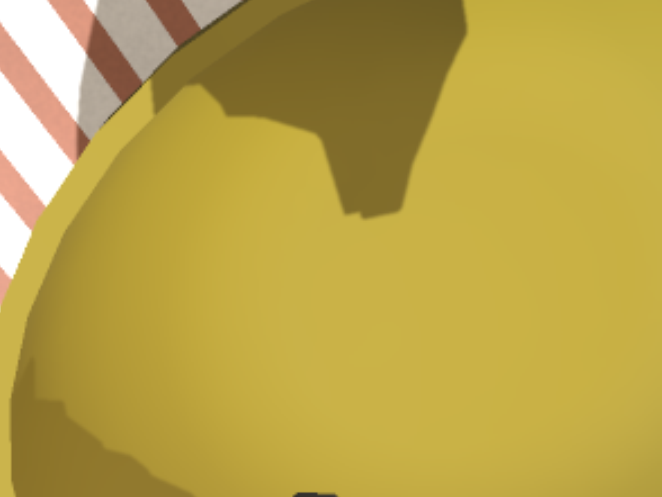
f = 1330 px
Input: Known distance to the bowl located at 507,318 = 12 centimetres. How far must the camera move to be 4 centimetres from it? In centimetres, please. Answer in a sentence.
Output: That would be 8 centimetres.
